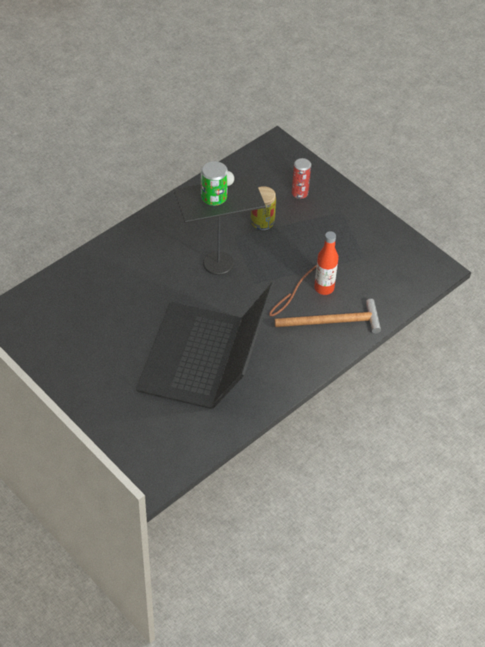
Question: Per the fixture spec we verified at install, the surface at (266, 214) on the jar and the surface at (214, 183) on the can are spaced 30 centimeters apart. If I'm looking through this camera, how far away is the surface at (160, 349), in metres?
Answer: 2.69 m

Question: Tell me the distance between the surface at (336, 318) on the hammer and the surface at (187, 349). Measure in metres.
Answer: 0.35 m

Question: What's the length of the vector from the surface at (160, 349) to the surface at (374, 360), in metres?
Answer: 0.9 m

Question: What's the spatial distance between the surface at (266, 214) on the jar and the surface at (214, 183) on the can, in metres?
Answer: 0.3 m

